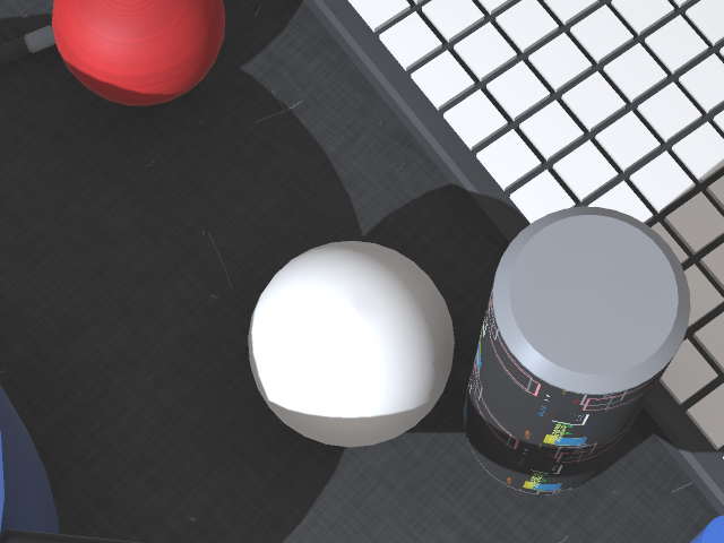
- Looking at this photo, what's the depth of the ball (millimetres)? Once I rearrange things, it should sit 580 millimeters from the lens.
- 521 millimeters
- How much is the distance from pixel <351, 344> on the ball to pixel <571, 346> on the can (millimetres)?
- 92 millimeters
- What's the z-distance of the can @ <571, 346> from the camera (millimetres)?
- 450 millimeters
